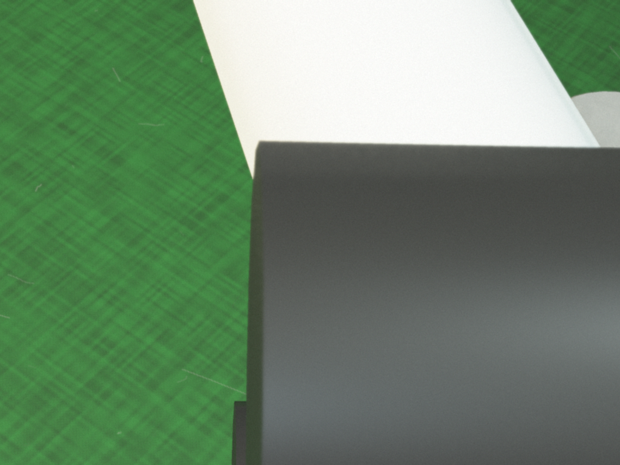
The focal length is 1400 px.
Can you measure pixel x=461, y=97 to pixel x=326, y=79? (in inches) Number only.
1.1

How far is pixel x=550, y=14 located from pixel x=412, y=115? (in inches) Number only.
22.1

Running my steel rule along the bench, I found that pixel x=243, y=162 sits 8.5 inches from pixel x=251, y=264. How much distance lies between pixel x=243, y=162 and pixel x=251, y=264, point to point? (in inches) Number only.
8.5

